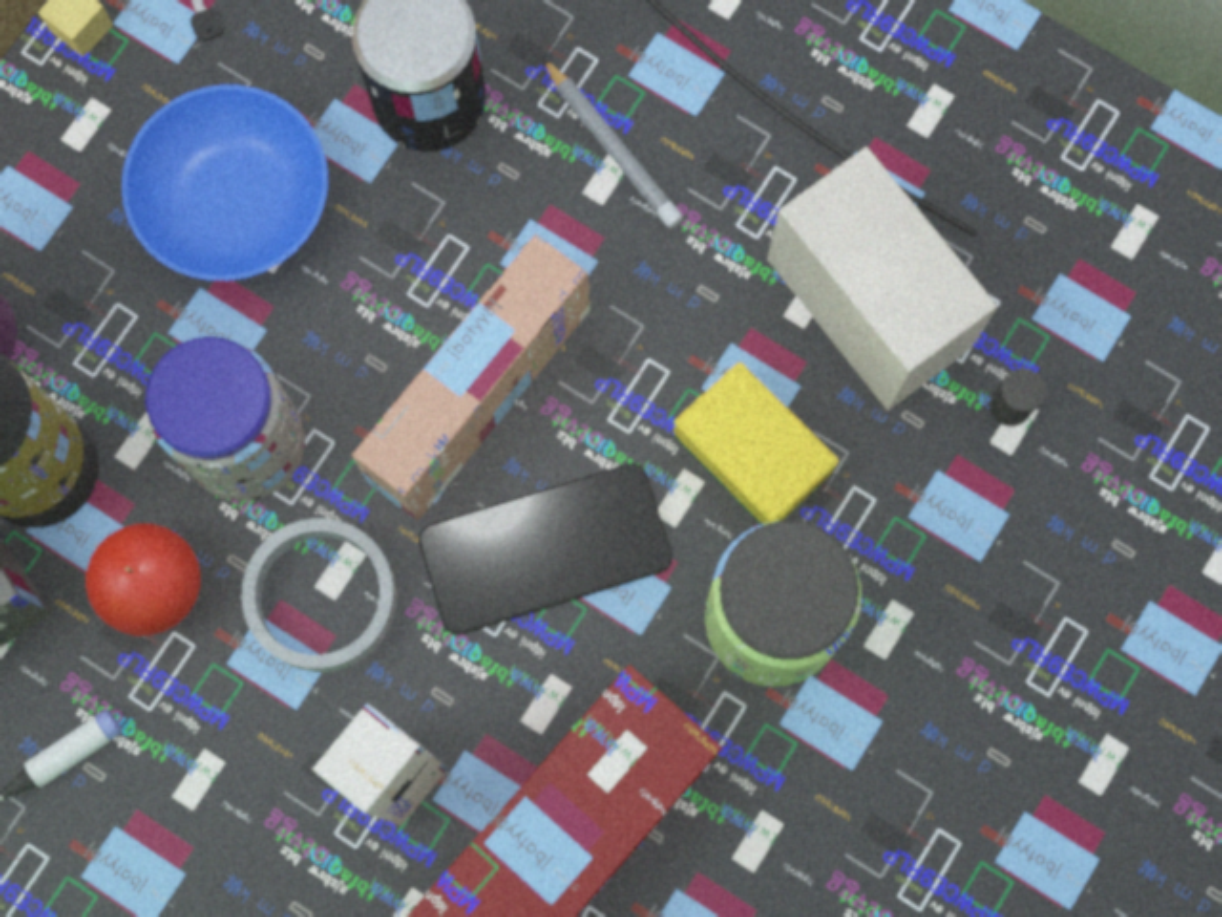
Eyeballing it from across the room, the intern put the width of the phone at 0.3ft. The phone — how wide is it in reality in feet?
about 0.2ft

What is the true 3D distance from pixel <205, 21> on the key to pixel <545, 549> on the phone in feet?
about 1.4ft

